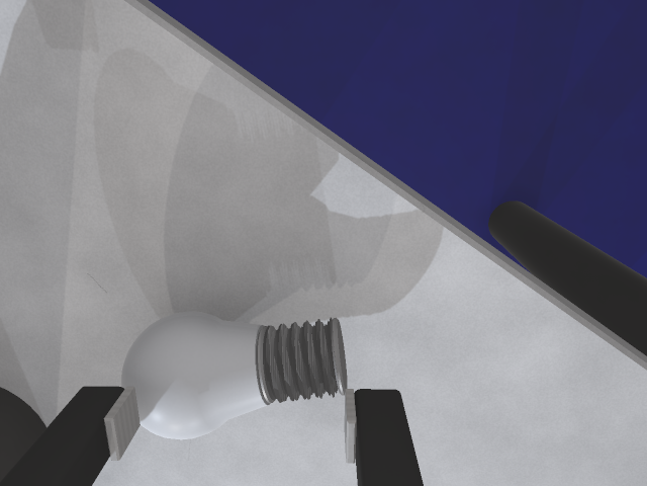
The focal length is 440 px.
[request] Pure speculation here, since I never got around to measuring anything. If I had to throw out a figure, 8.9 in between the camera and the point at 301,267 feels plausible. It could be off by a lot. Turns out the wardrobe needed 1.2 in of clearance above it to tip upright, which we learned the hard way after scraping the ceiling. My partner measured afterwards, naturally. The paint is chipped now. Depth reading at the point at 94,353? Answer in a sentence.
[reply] The range from the camera to the point at 94,353 is 6.9 in.
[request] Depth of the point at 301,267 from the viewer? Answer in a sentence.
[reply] The scene depth at the point at 301,267 is 6.3 in.
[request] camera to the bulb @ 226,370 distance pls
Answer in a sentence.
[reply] The range from the camera to the bulb @ 226,370 is 5.3 in.
